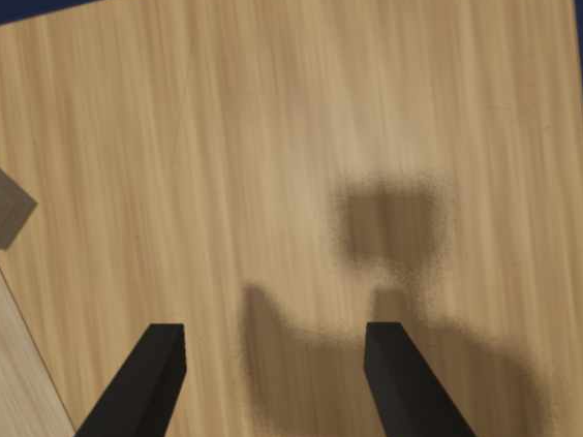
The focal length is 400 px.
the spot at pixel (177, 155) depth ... 7.9 inches
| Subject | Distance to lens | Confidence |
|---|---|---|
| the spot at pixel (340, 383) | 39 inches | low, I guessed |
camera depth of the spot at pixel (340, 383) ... 7.5 inches
